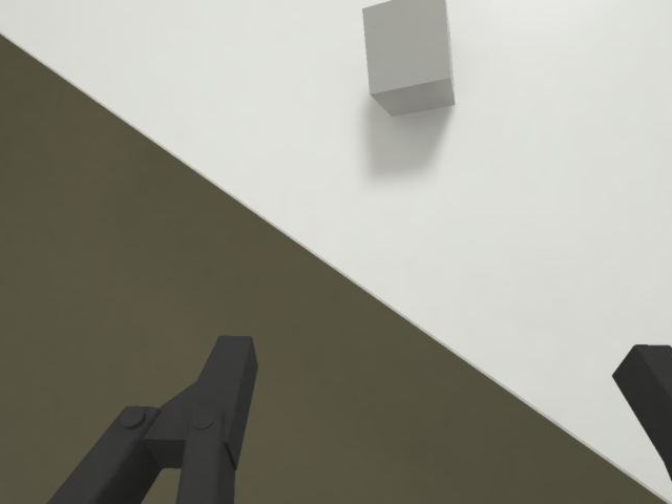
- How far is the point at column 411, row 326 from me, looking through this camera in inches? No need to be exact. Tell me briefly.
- Maybe 38 in.
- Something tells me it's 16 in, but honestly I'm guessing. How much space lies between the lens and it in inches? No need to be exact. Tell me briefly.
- Close to 38 in.
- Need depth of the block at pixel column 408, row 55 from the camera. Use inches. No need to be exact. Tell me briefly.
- Maybe 5 in.
